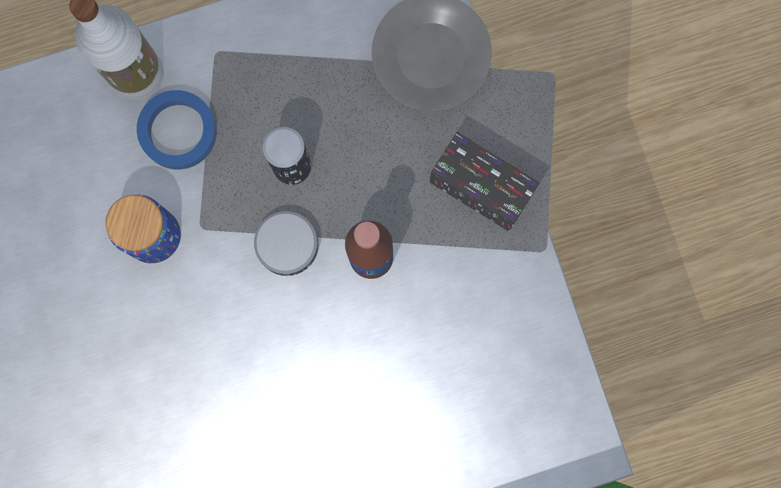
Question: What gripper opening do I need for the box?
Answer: 0.08 m

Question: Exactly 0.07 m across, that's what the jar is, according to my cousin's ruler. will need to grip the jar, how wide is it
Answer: 0.07 m

